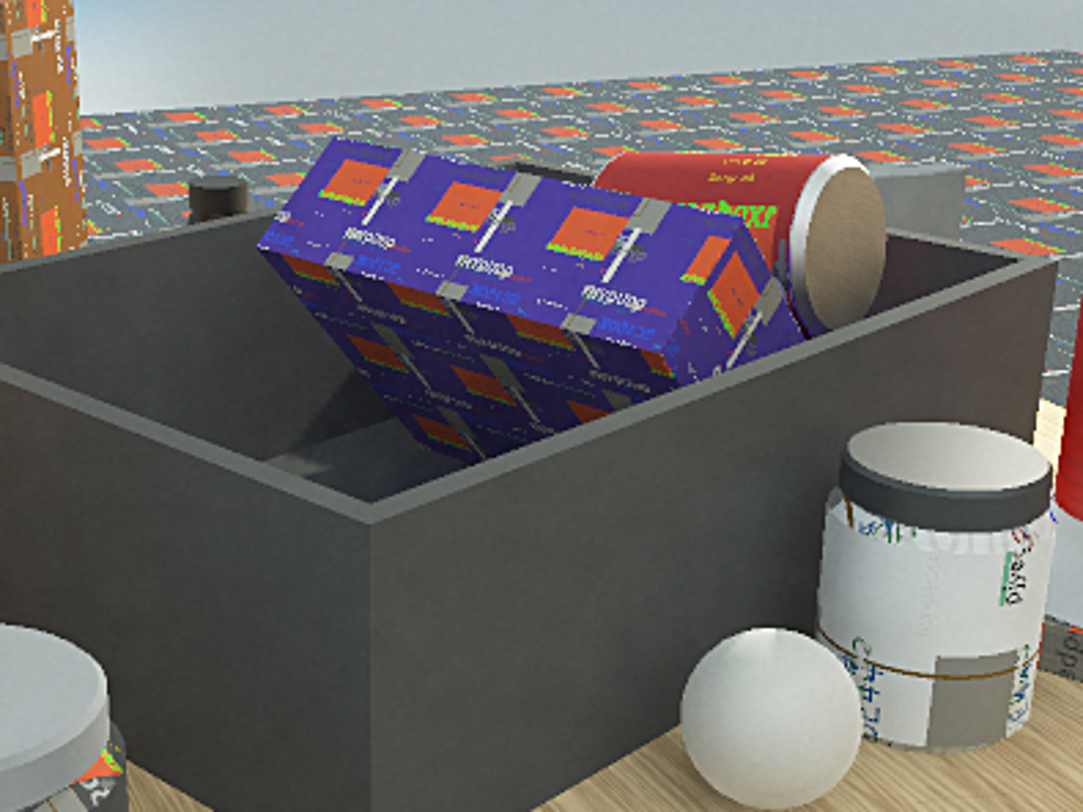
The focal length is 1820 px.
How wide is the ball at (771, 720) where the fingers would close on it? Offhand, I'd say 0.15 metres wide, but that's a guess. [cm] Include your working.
Depth ~ 56.2 cm
Edge pixels: (708, 654), (836, 782)
Apparent span = sqrt((836 - 708)**2 + (782 - 654)**2) = 181 px
True span = depth * apparent span / focal length = 56.2 * 181 / 1820 = 5.6 cm
